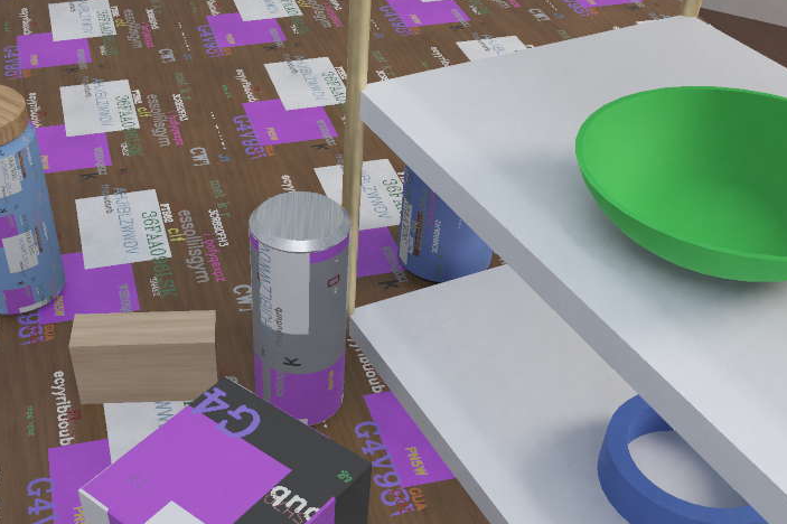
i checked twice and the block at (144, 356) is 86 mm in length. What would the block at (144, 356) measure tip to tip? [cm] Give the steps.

Real size = 8.6 cm (from the question)
There's nothing to calculate: the length is 8.6 cm.
